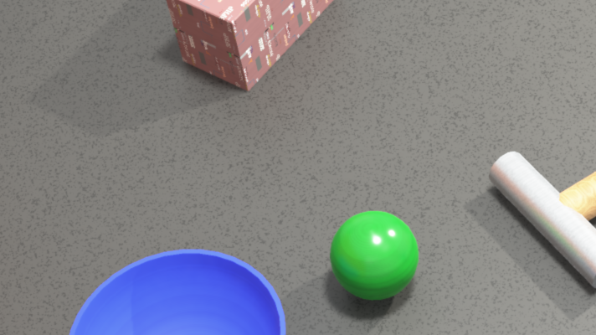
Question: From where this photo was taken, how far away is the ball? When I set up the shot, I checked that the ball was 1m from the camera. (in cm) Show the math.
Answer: Depth ≈ 100.0 cm (your figure)
There's nothing to calculate: the depth is 100.0 cm.
